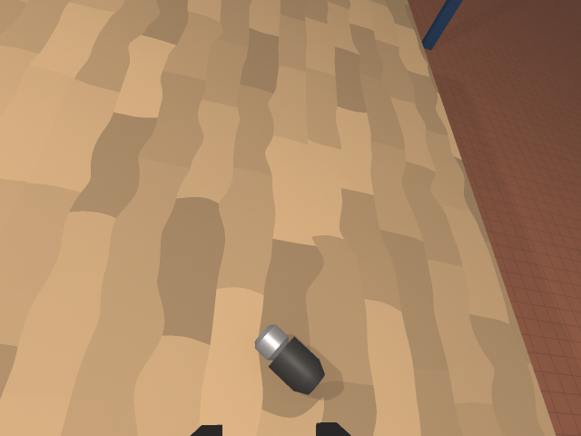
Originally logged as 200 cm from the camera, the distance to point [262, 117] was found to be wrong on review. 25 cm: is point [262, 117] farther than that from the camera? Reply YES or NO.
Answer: YES.
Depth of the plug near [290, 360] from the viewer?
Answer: 22 cm.
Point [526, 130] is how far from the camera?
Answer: 178 cm.
